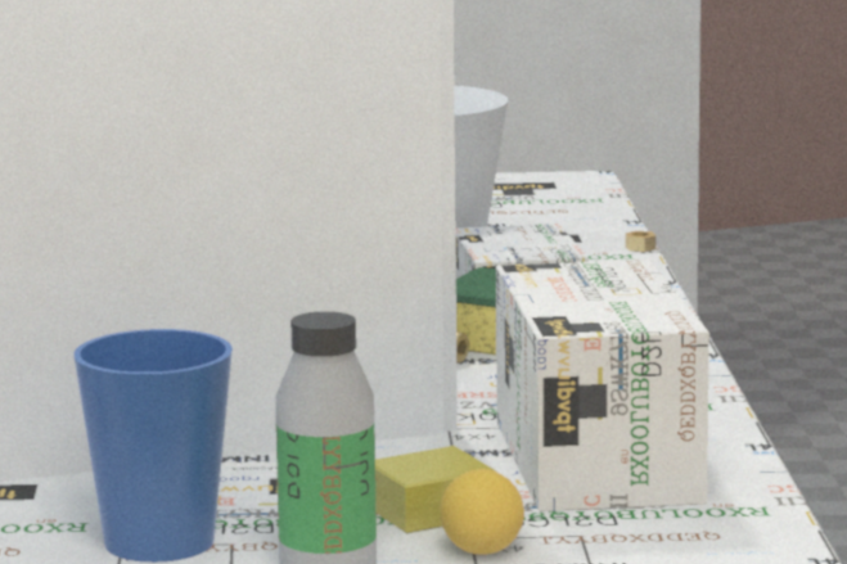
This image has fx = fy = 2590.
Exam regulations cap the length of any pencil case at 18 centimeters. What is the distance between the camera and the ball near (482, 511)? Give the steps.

Actual size ≈ 3.9 cm
Opposite edges: (452, 481), (512, 541)
Size in pixels = √((512 − 452)² + (541 − 481)²) = 85 px
Distance from the camera = focal length × actual size / size in pixels = 2590 × 3.9 / 85 = 118.8 cm
